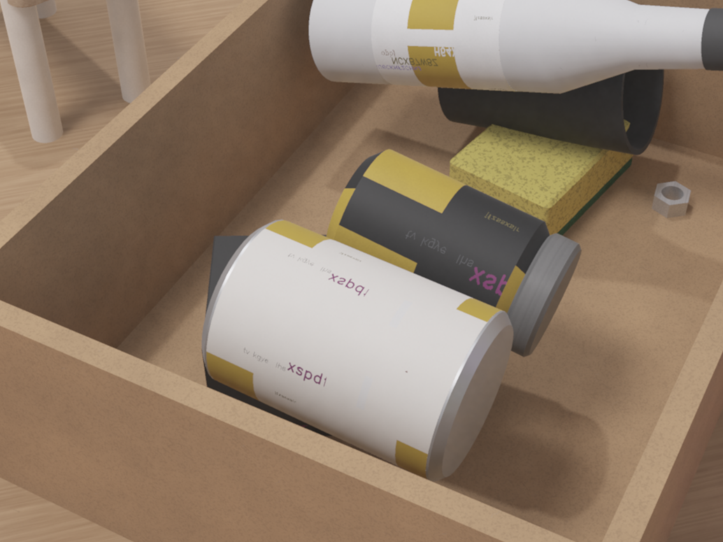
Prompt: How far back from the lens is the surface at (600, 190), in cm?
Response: 73.1 centimetres

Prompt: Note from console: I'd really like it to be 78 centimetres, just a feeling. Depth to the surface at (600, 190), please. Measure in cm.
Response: 73.1 centimetres

